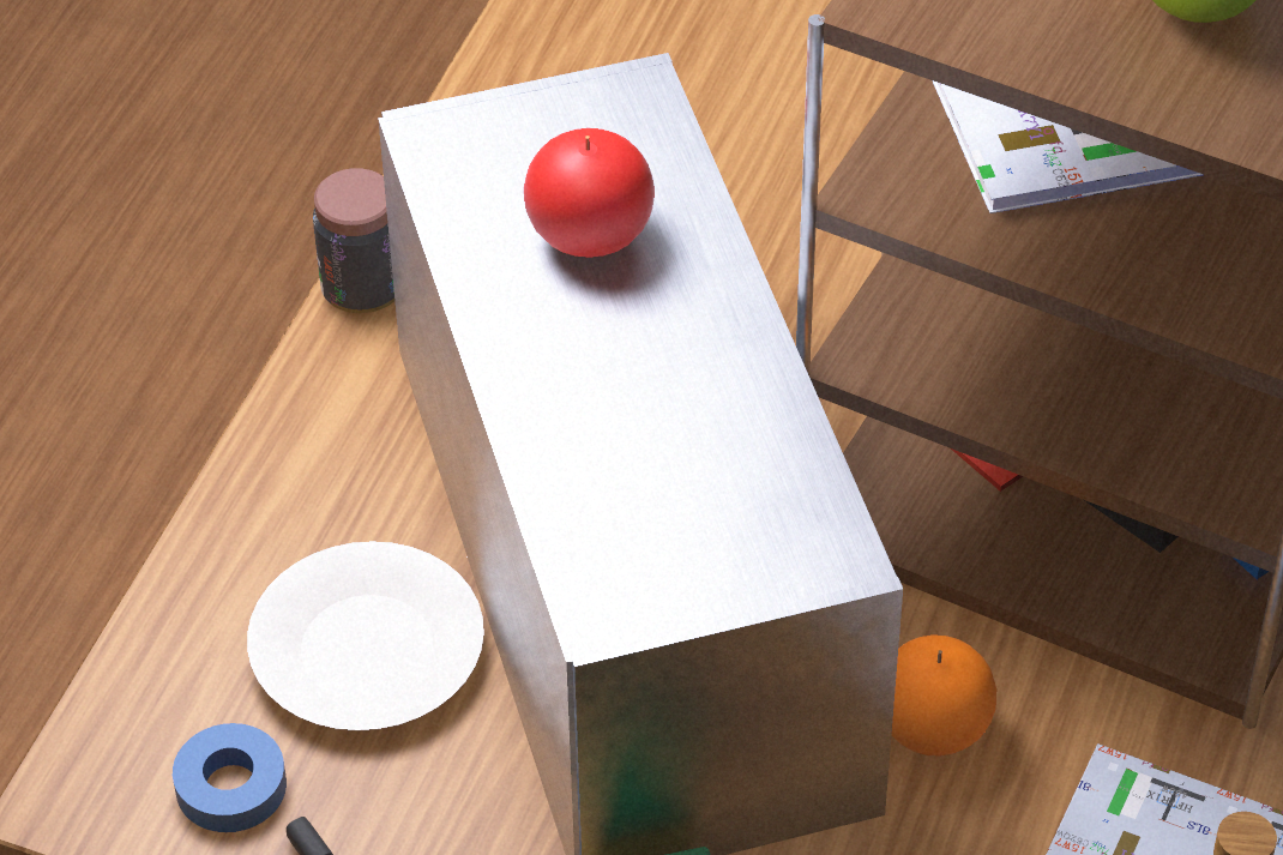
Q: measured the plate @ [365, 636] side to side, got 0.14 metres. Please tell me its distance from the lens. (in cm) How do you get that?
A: Actual size = 14.0 cm (from the question)
Edge pixels: (247, 636), (482, 636)
Apparent size = 482 - 247 = 235 px
Focal length ≈ 3370 px
Distance = focal length × actual size / apparent size = 3370 × 14.0 / 235 = 200.8 cm
